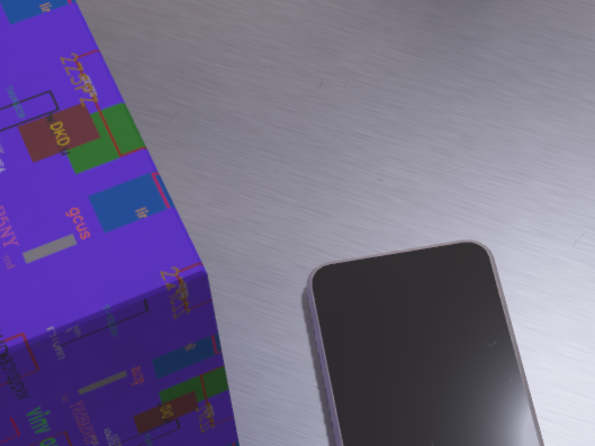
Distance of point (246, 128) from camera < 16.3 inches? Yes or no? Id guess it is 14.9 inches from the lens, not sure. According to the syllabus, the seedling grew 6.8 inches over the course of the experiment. No.
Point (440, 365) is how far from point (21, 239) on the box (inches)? 9.1
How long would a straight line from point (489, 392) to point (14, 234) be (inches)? 9.3
